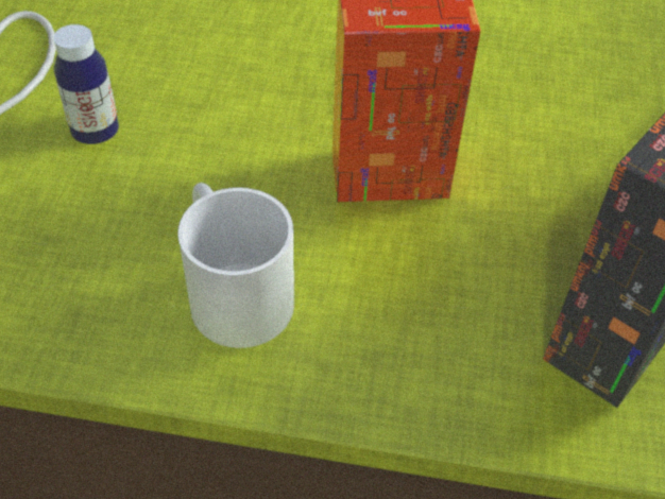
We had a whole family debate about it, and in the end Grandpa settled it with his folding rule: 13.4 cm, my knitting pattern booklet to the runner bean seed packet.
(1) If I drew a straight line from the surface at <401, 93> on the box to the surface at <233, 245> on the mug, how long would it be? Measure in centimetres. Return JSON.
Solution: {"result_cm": 17}
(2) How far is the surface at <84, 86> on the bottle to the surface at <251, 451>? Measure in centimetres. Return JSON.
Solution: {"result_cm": 79.4}
